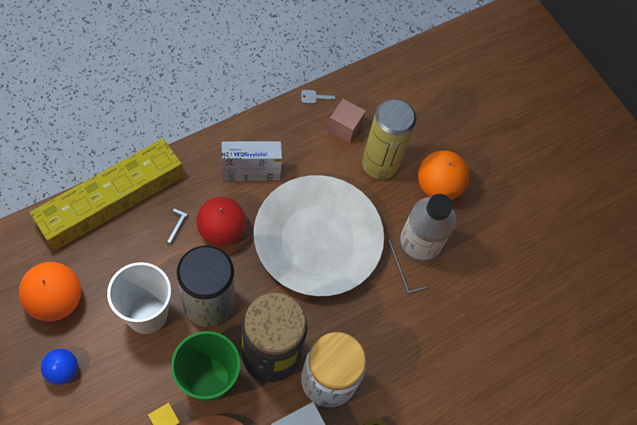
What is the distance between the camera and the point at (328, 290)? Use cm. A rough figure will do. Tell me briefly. About 105cm.
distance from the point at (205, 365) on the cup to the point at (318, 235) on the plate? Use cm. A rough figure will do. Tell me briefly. Approximately 23cm.
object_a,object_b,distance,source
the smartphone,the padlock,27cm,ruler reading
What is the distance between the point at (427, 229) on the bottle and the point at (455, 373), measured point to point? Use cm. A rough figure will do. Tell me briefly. Straight line: 19cm.
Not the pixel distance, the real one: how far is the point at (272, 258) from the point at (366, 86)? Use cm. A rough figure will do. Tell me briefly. ~31cm
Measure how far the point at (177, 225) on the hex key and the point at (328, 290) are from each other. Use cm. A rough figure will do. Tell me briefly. About 22cm.
